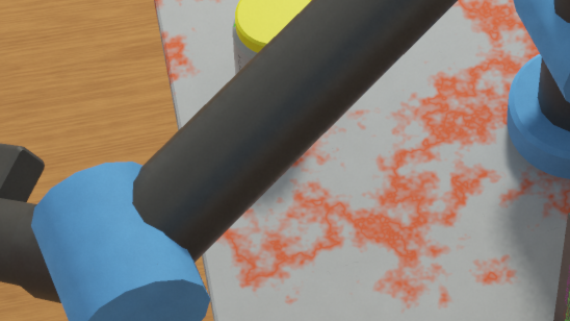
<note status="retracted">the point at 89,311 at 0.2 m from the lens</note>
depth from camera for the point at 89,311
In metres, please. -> 1.4 m
